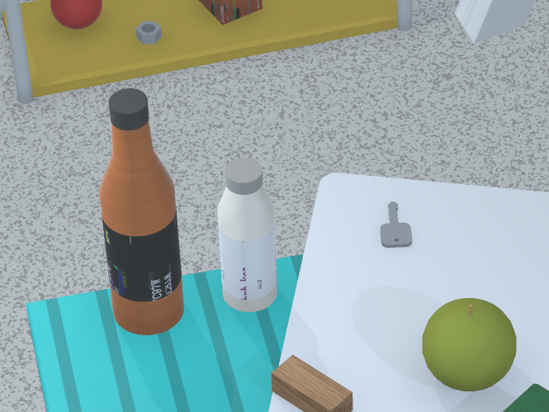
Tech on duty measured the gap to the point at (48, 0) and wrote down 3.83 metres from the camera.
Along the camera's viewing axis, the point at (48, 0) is 3.83 metres out.
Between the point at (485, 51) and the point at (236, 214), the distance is 1.75 metres.
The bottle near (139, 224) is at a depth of 2.01 metres.
